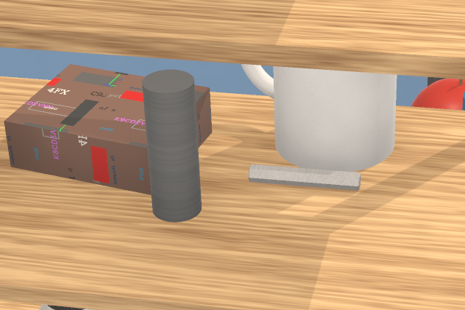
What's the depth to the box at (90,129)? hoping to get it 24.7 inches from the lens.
around 26.4 inches
